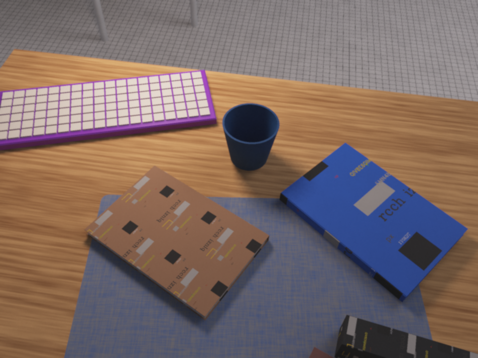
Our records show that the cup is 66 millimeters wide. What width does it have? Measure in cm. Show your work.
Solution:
Real size ~ 6.6 cm (as stated)
So the width is 6.6 cm.
